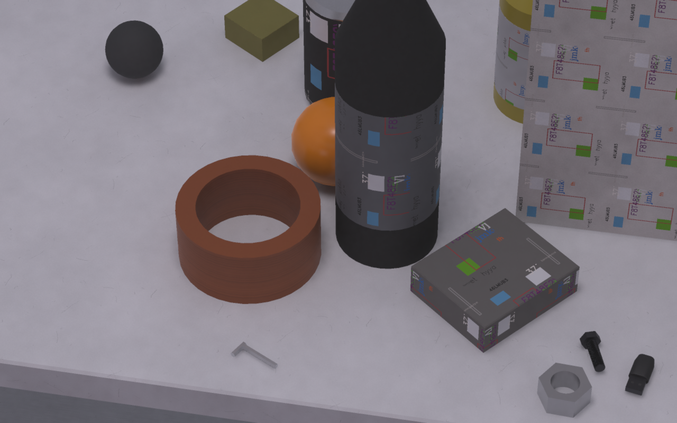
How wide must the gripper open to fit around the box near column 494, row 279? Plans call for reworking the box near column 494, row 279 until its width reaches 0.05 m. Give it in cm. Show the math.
Depth ≈ 152.2 cm
Edge pixels: (439, 314), (548, 242)
Span in pixels = √((548 − 439)² + (314 − 242)²) = 131 px
Focal length ≈ 2120 px
True span = depth × span in pixels / focal length = 152.2 × 131 / 2120 = 9.4 cm
